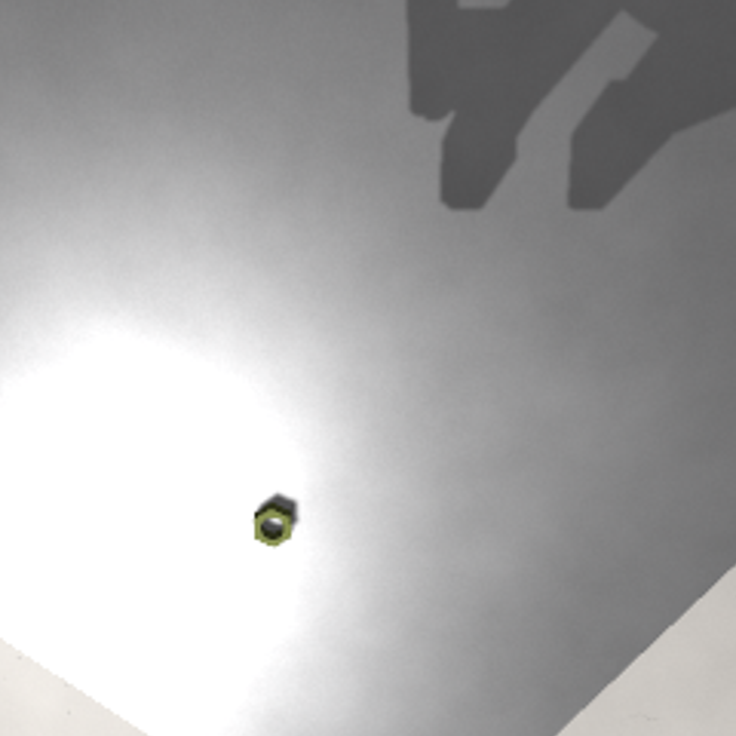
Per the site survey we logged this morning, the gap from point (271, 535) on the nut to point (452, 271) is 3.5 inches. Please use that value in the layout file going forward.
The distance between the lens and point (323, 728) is 10.8 inches.
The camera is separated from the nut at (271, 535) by 10.1 inches.
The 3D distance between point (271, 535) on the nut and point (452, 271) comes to 3.5 inches.
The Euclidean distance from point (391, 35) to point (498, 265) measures 2.5 inches.
